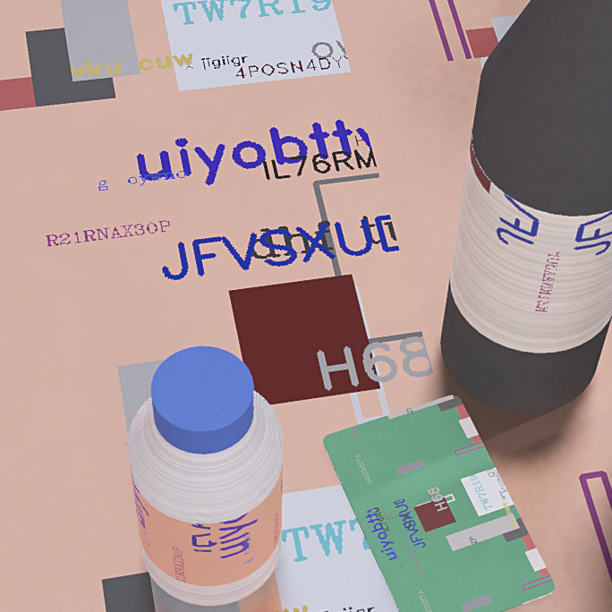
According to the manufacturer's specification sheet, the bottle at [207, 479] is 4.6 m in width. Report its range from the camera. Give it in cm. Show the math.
4.6 m can't be right, so I'll go by the picture.
True size ~ 4.6 cm
Endpoints: (131, 476), (282, 476)
Size in the image = 282 - 131 = 151 px
Focal length ~ 1670 px
Distance = focal length * true size / size in the image = 1670 * 4.6 / 151 = 50.9 cm
